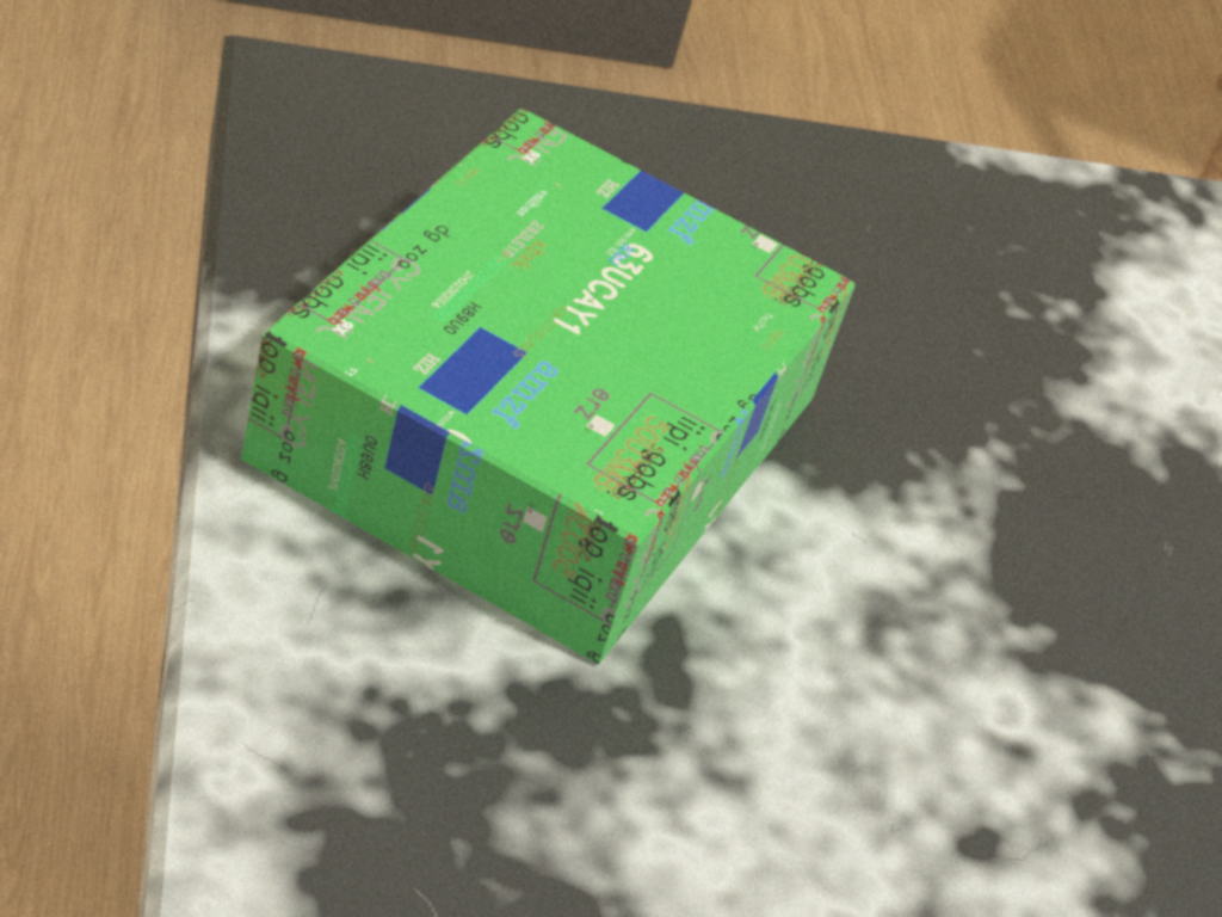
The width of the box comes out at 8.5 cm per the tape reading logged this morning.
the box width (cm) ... 8.5
